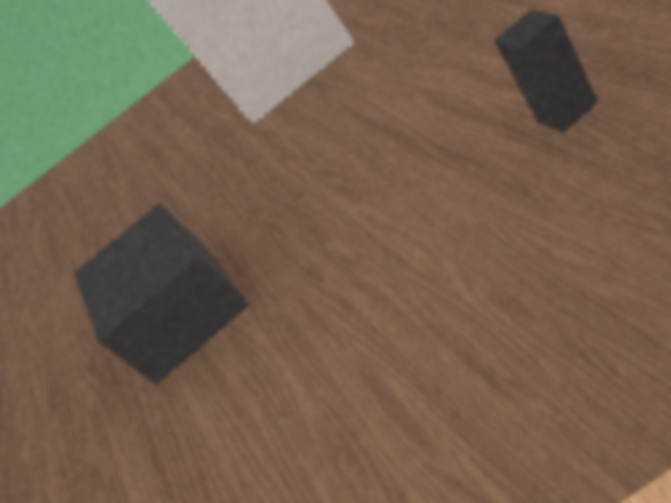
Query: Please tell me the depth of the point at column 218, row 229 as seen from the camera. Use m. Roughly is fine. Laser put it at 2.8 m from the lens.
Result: 2.8 m
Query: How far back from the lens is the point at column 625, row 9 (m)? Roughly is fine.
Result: about 2.3 m
